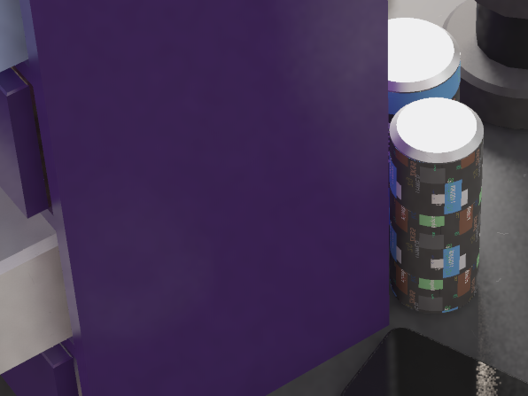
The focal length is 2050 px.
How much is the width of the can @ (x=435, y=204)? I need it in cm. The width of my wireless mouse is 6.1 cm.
5.2 cm
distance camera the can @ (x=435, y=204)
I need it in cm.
115.8 cm
